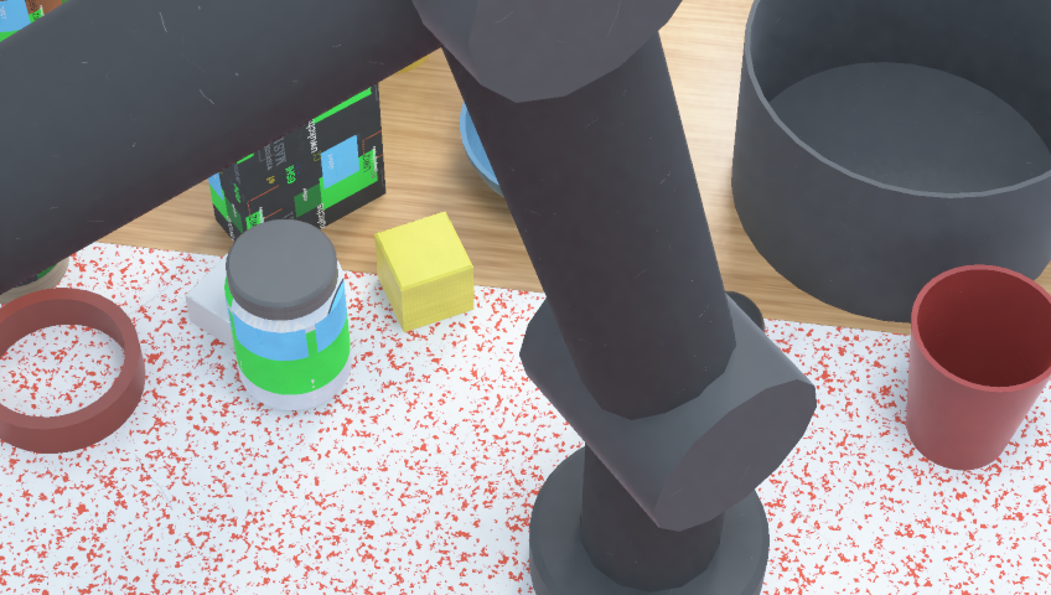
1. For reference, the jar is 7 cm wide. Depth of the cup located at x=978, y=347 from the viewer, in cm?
Depth: 133 cm.
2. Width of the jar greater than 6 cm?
yes
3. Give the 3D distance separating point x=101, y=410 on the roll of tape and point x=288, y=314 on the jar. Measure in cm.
Straight line: 14 cm.
